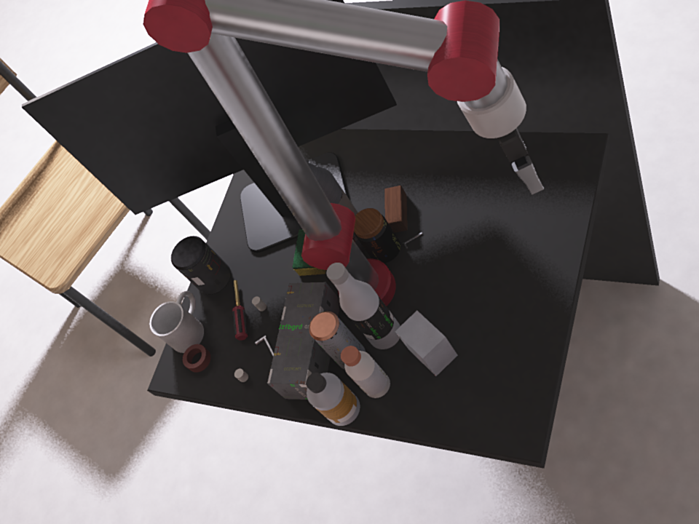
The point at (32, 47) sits 12.4 feet from the camera.
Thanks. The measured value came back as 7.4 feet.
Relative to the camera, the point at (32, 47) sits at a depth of 7.4 feet.
